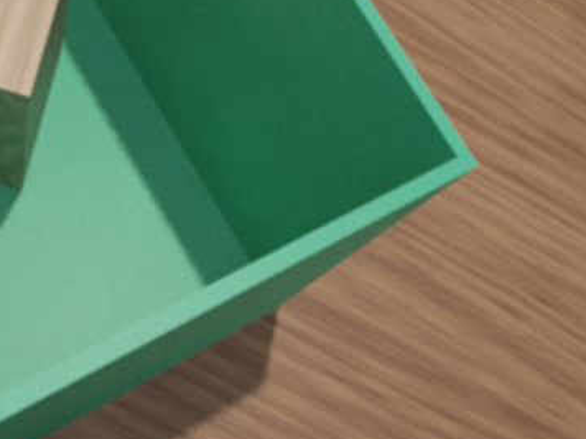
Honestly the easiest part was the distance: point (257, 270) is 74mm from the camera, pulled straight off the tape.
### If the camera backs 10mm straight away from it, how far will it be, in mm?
84mm

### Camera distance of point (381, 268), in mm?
166mm

